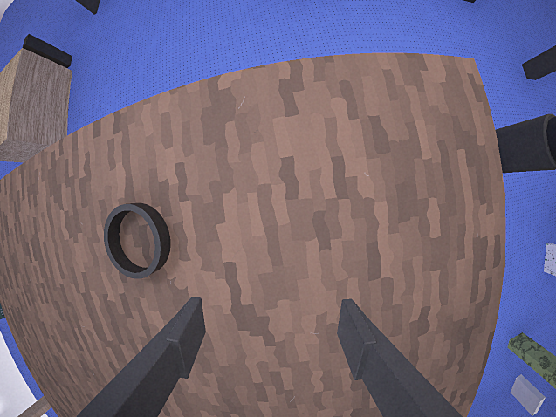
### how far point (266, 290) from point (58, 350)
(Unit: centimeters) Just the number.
52.1

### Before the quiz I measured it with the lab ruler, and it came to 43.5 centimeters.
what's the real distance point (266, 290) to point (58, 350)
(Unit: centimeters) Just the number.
43.5

